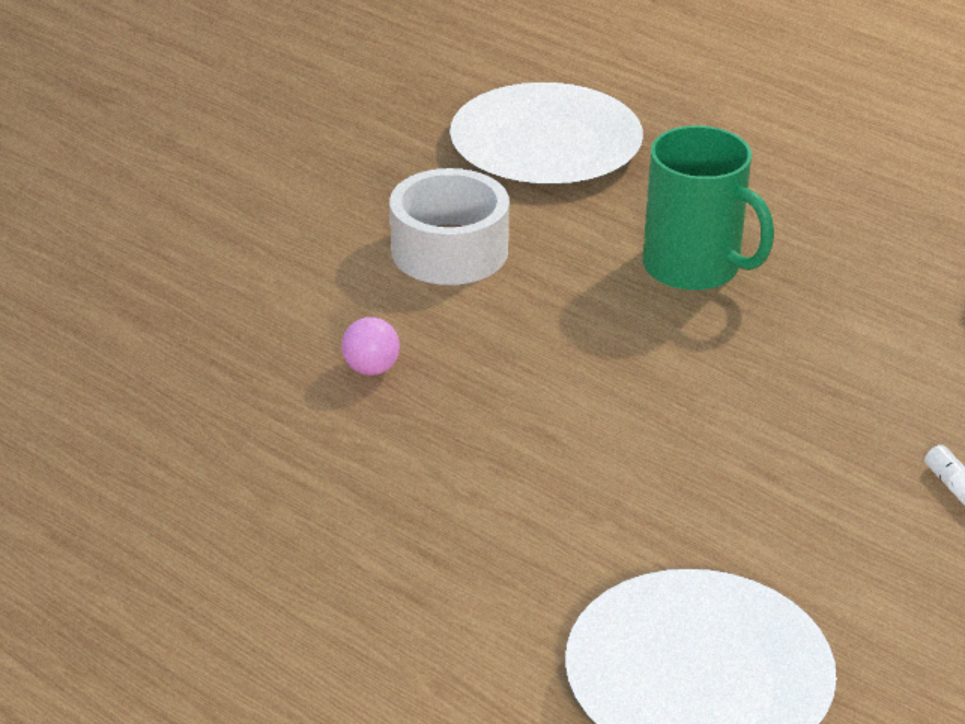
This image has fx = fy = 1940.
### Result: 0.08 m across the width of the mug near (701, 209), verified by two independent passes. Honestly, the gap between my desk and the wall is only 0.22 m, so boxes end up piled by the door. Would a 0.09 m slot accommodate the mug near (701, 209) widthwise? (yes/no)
Yes.

